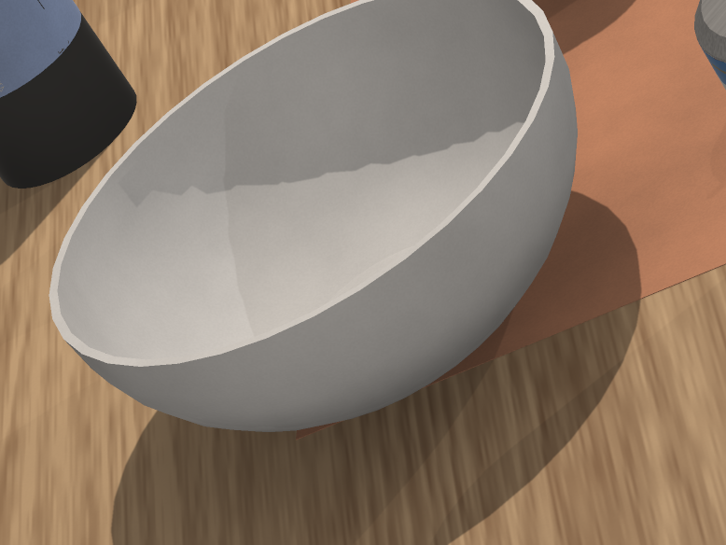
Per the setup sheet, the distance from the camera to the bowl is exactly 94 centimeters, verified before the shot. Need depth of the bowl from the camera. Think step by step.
Depth = 94.0 cm (your figure)
Answer: 94.0 cm
